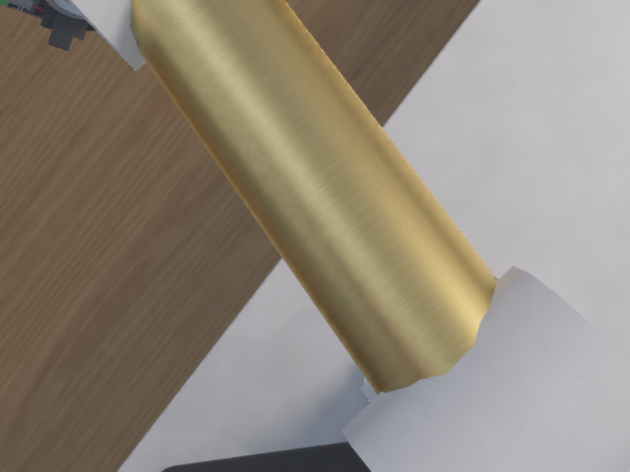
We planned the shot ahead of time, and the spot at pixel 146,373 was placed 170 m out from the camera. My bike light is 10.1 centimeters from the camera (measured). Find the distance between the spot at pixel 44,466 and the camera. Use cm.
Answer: 174.2 centimeters
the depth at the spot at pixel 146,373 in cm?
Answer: 170 m can't be right. It looks like about 174.9 centimeters.
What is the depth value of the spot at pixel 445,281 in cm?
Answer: 47.1 centimeters
